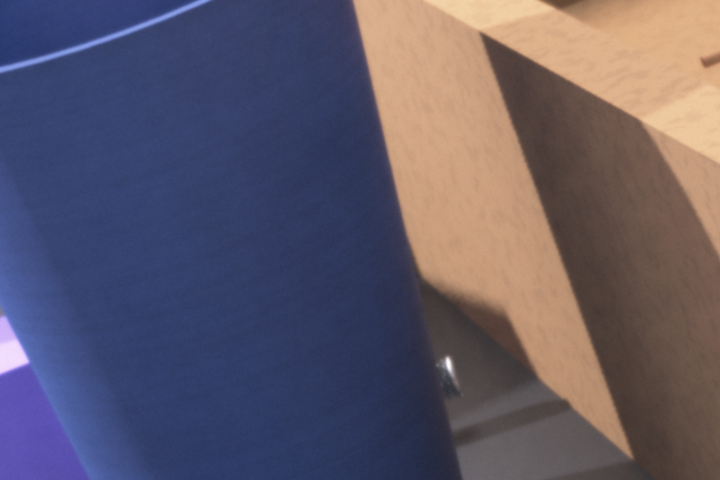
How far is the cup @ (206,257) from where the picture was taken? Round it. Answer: roughly 49 cm
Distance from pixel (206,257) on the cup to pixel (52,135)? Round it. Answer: roughly 3 cm
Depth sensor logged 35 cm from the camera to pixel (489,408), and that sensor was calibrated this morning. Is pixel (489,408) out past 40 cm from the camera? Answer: no
